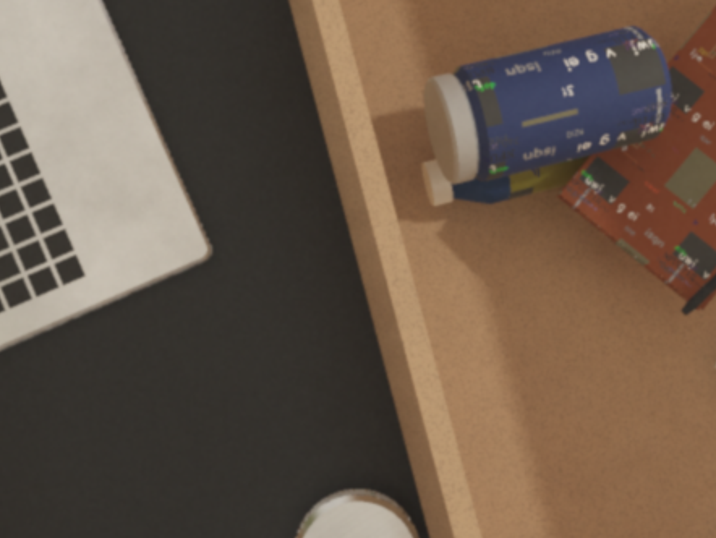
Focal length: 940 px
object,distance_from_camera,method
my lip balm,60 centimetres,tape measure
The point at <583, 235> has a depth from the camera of 66 centimetres.
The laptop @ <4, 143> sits 65 centimetres from the camera.
